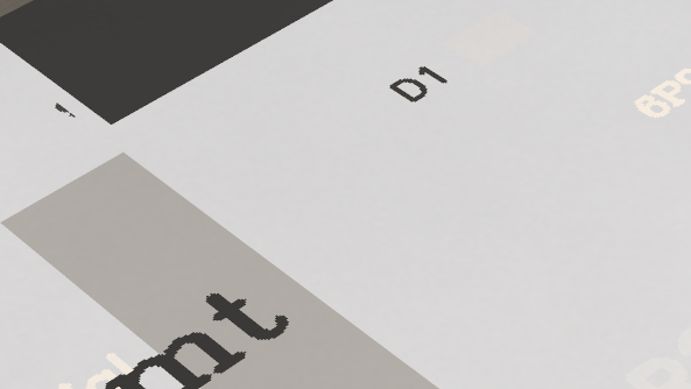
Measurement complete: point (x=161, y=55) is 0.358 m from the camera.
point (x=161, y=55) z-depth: 0.358 m
